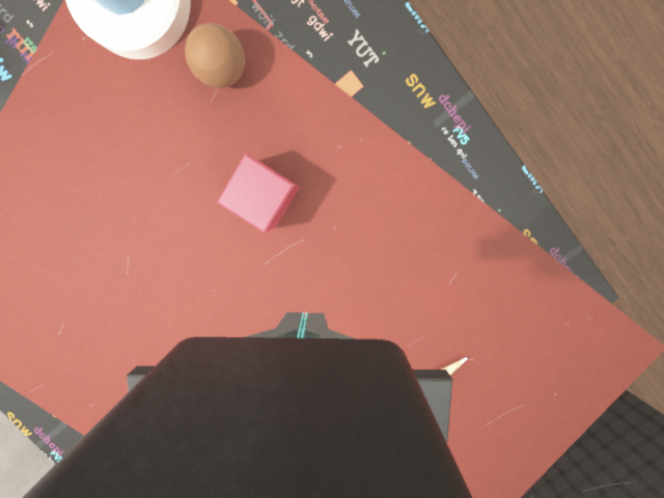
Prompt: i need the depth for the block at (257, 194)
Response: It's 24.7 cm away.

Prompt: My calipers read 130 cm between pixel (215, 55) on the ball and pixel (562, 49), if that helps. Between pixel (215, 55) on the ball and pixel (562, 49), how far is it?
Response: I get 130 cm.

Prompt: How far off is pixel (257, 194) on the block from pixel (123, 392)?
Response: I get 24.8 cm.

